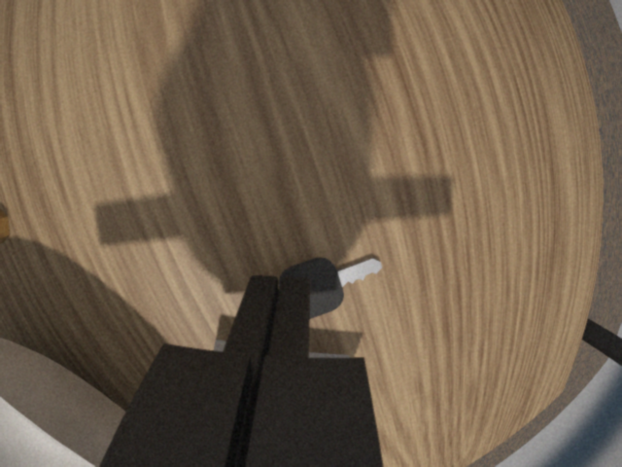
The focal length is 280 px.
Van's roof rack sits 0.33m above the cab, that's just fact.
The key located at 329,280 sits 0.11m from the camera.
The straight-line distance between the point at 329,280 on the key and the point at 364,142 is 0.05m.
